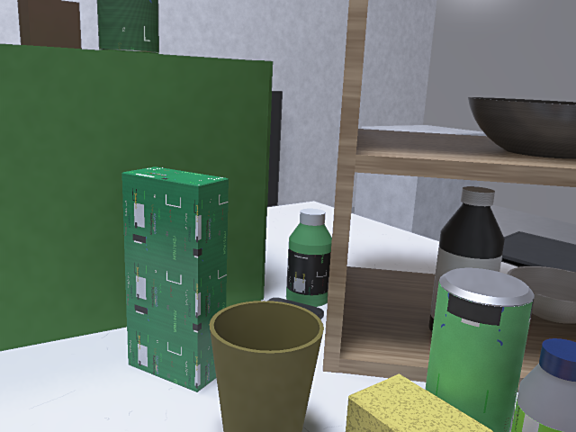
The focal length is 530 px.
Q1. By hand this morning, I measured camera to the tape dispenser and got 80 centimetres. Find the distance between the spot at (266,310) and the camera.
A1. About 40.6 centimetres

